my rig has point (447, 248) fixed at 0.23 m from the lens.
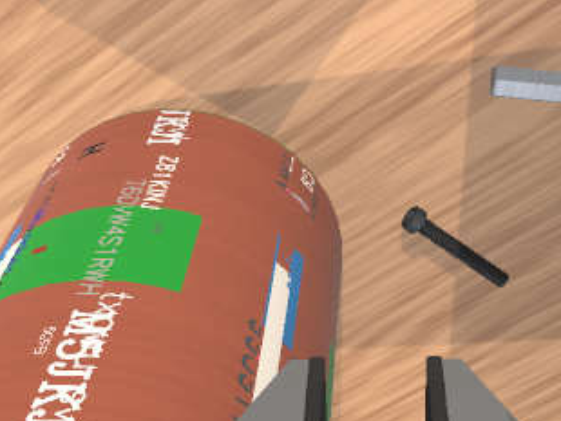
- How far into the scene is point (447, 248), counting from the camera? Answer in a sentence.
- It's 0.23 m.
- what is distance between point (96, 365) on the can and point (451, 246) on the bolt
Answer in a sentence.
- It comes to 0.105 m.
